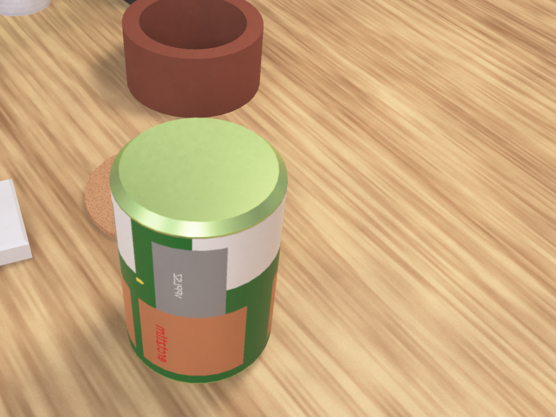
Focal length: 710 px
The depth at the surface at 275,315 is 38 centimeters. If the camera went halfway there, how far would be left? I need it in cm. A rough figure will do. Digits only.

19

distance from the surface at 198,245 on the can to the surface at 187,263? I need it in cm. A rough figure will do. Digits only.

1

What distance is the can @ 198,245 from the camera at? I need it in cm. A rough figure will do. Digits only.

27

